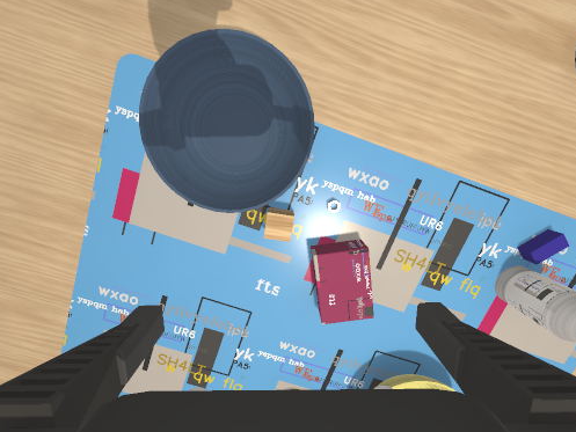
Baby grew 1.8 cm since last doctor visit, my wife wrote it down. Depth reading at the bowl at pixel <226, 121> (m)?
0.28 m
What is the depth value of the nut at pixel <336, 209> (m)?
0.3 m
